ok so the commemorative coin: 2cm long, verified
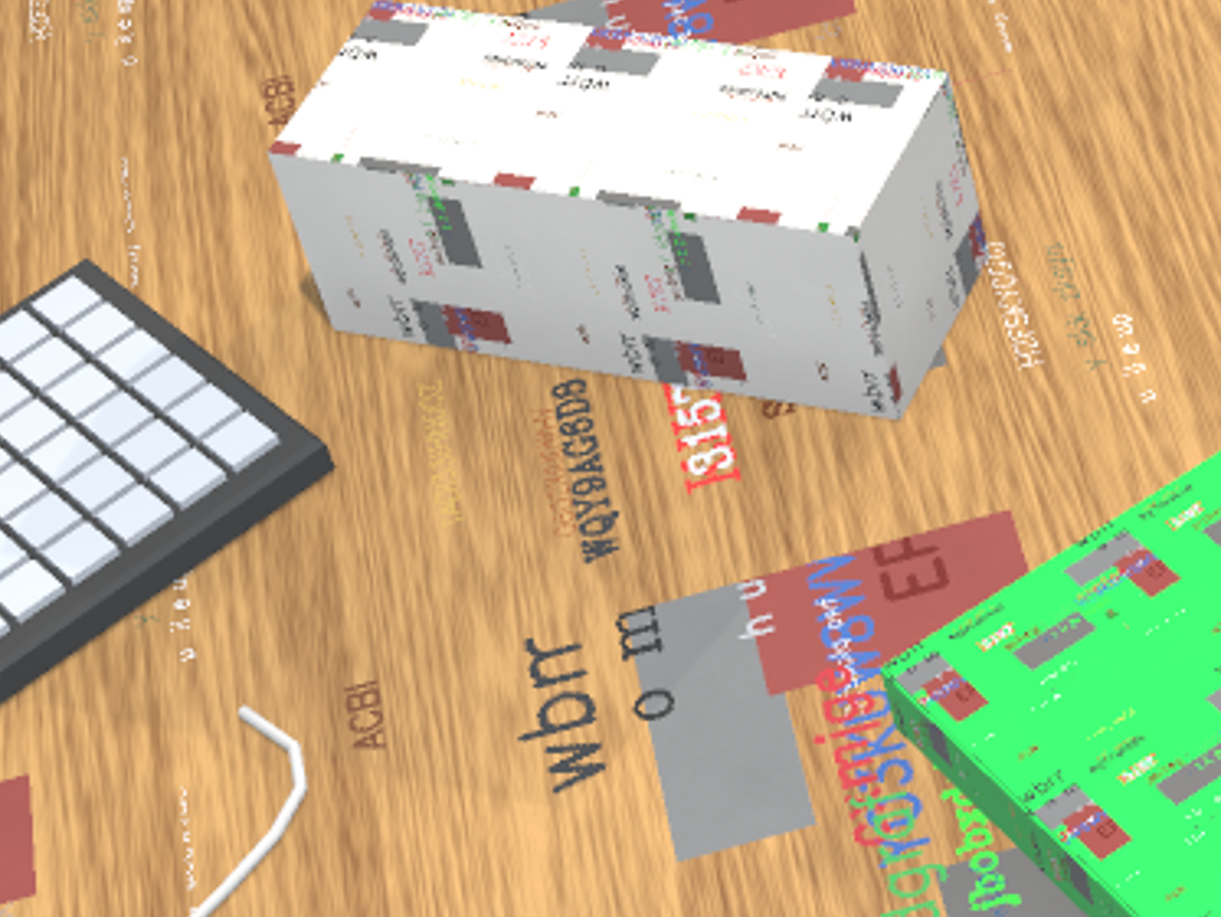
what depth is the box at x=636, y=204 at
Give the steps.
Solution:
Actual span ≈ 20.9 cm
Edges: (274, 162), (986, 253)
Span in the image = √((986 − 274)² + (253 − 162)²) = 718 px
Focal length ≈ 4250 px
Distance from the camera = focal length × actual span / span in the image = 4250 × 20.9 / 718 = 123.7 cm
